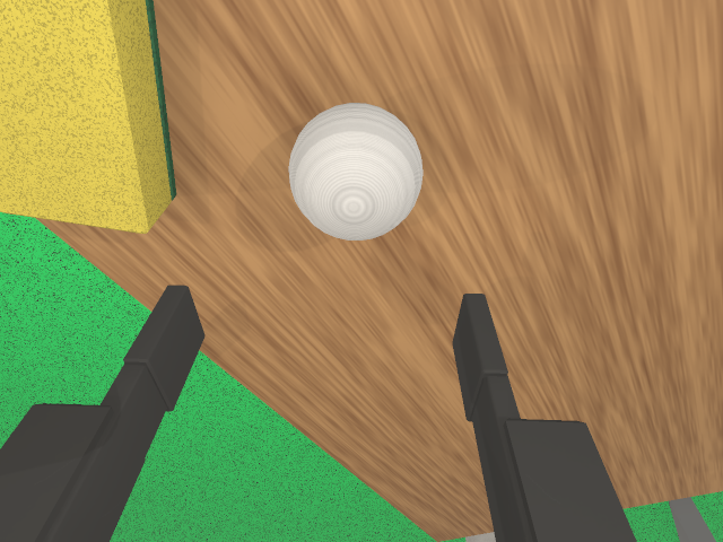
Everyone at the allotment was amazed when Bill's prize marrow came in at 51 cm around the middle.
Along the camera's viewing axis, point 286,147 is 20 cm out.
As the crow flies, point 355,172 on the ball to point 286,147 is 7 cm.
